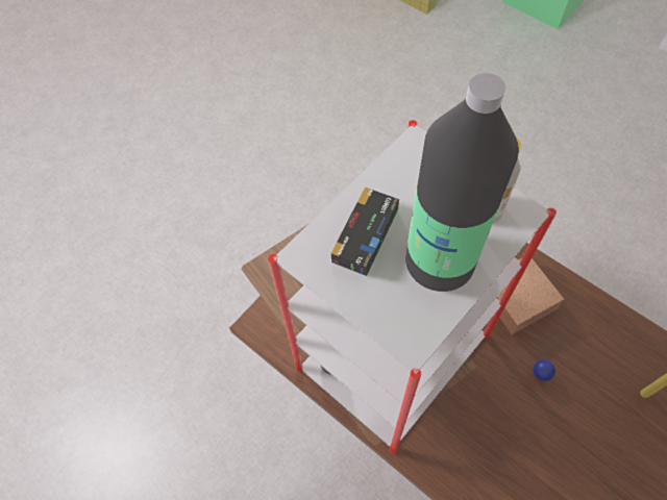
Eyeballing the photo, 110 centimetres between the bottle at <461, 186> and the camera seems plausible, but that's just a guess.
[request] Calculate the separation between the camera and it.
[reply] ~56.8 centimetres.
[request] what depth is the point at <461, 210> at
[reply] ~60.2 centimetres.
